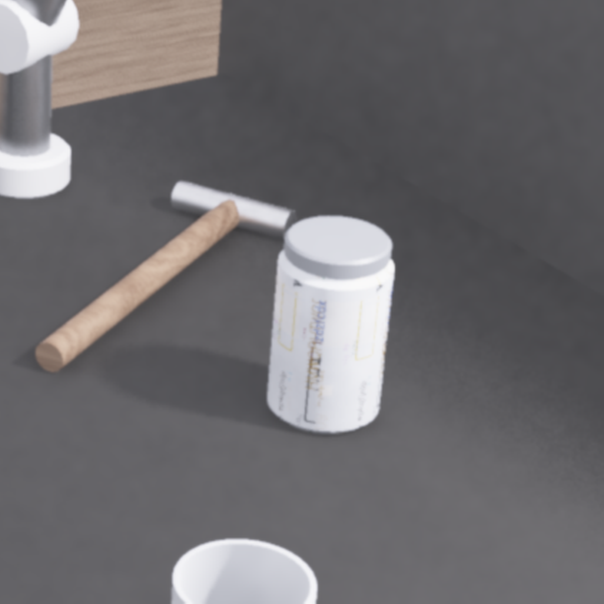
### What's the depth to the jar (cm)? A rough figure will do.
Its depth is about 140 centimetres.

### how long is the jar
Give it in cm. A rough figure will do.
I'd say 16 centimetres.

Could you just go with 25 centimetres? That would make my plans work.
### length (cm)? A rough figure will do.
close to 16 centimetres

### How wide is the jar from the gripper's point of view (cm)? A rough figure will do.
8 centimetres wide.

